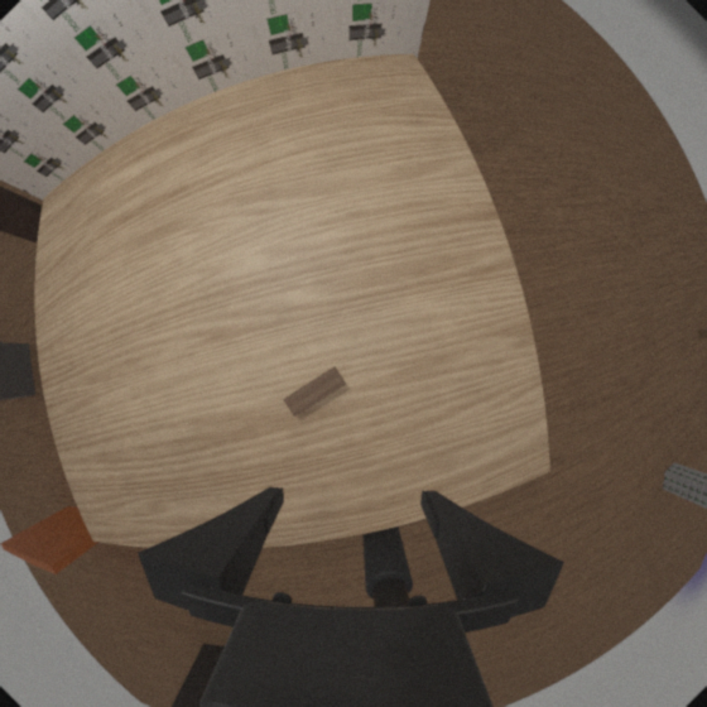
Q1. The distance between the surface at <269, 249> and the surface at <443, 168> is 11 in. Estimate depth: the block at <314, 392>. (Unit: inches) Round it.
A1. That's 14 in.

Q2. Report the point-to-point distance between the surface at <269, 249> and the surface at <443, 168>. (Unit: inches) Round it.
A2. The answer is 11 in.

